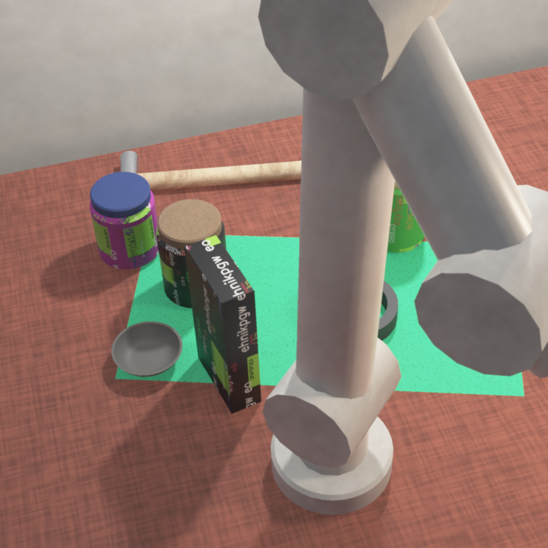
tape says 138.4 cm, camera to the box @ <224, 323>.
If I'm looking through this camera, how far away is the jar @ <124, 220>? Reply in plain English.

Seen from the camera, the jar @ <124, 220> lies at a depth of 165.4 cm.

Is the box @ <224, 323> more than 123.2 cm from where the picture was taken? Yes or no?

yes

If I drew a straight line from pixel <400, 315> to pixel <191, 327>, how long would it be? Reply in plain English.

Pixel <400, 315> and pixel <191, 327> are 32.4 cm apart.

